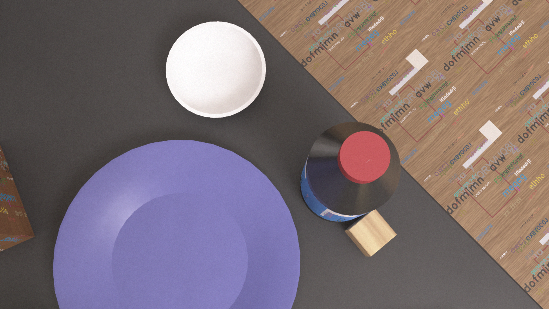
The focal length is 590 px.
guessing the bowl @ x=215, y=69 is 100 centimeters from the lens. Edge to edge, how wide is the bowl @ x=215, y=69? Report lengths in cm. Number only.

8.2

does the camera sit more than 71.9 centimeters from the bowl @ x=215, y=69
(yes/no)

no

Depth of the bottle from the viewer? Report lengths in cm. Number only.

34.8

